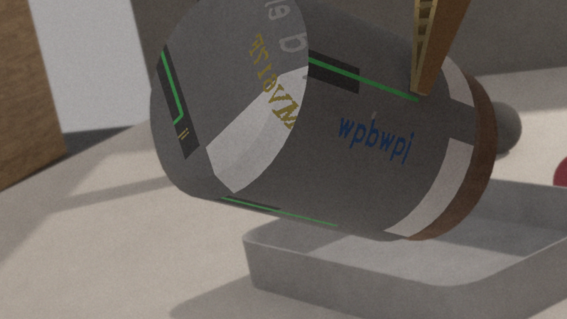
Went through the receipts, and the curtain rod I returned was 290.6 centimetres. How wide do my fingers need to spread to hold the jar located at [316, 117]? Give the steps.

Depth ≈ 45.4 cm
Opposite edges: (298, 221), (350, 13)
Span in pixels = √((350 - 298)² + (221 - 13)²) = 214 px
Focal length ≈ 1290 px
True span = depth × span in pixels / focal length = 45.4 × 214 / 1290 = 7.5 cm
